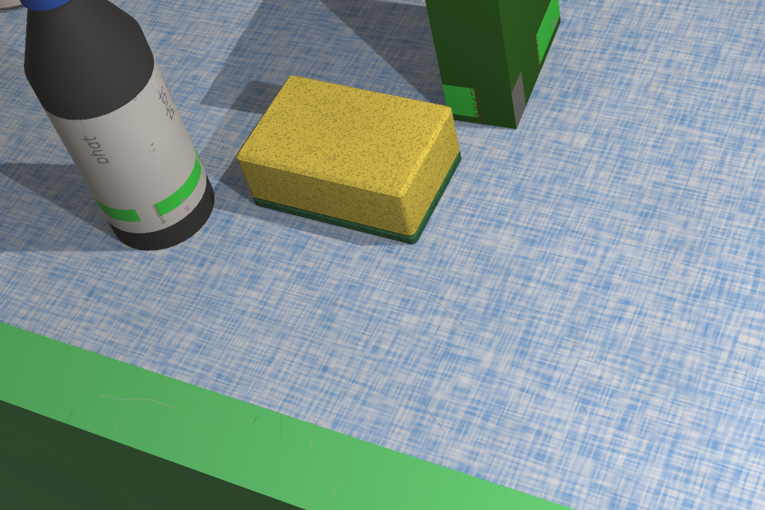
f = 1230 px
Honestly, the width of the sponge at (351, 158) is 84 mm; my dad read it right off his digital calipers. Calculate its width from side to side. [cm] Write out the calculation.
Real size = 8.4 cm (your figure)
No estimate is needed, so the answer is 8.4 cm.
